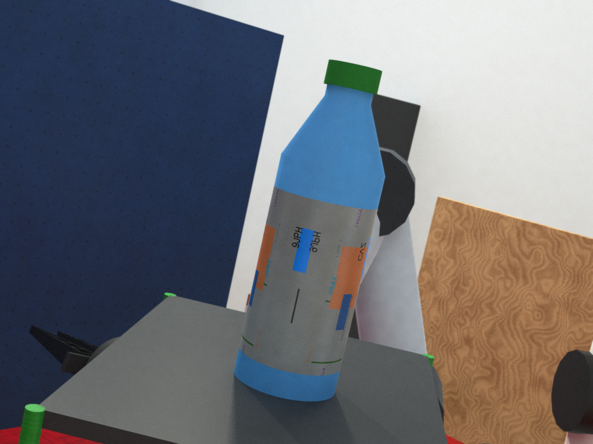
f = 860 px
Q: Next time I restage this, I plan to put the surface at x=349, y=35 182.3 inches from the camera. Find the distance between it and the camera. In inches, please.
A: 163.8 inches
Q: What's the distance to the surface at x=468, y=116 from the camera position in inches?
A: 152.2 inches
